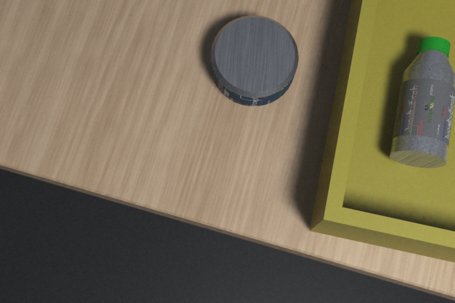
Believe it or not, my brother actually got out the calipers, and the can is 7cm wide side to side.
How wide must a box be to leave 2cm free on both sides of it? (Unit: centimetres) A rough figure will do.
11cm
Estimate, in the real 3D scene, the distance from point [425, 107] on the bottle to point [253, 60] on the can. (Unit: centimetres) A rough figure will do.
14cm
